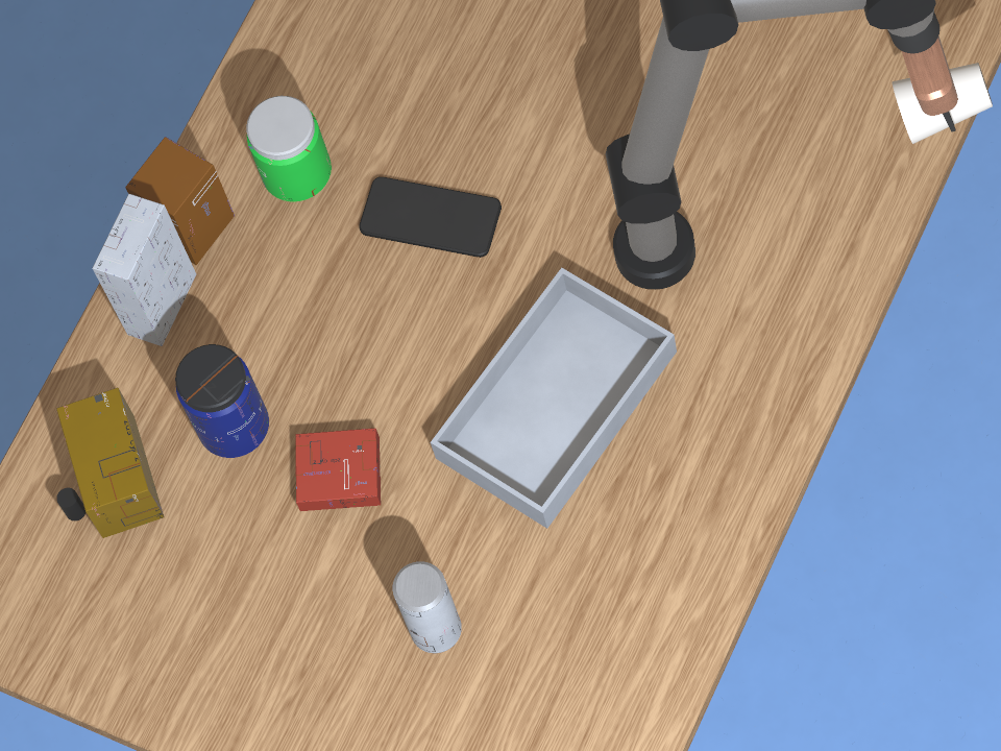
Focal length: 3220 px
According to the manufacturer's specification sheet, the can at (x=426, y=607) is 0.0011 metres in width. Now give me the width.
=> 0.0011 metres can't be right. It looks like about 0.05 metres.
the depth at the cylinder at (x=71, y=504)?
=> ~3.35 metres
